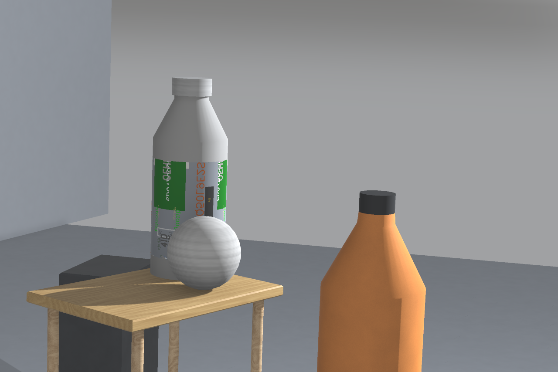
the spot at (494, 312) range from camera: 175.8 inches
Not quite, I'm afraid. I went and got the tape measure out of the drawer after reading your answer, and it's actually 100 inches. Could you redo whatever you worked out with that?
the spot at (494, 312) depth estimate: 100 inches
